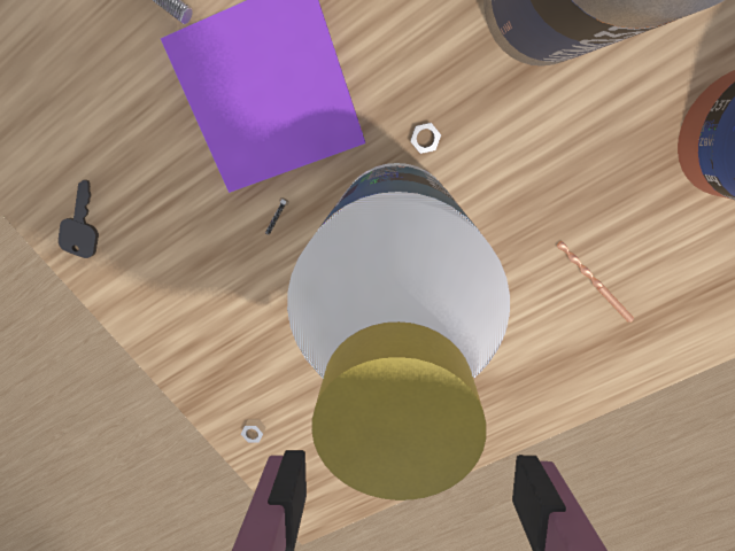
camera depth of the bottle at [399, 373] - 69 mm
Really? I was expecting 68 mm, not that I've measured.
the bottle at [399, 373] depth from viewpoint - 69 mm
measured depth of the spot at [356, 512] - 299 mm
